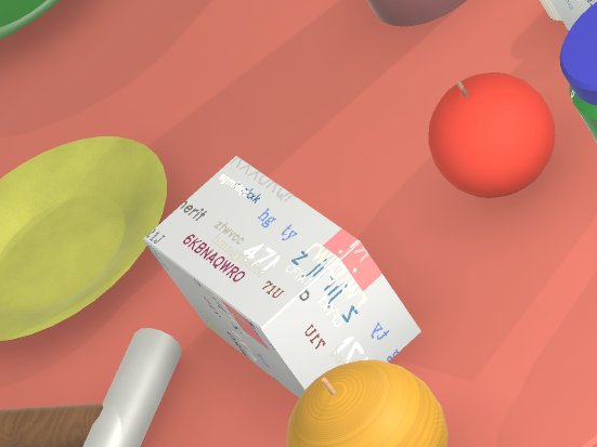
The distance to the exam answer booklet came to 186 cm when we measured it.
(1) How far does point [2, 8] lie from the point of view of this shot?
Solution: About 214 cm
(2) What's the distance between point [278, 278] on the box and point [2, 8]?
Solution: About 48 cm
